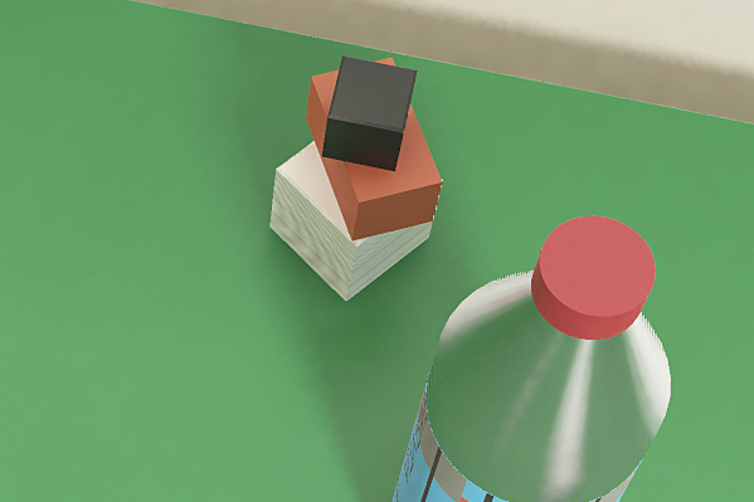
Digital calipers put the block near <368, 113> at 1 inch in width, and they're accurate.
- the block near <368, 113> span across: 1 inch
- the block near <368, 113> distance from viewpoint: 25.9 inches
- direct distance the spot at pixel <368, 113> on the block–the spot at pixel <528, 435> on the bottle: 6.4 inches
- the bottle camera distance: 21.4 inches
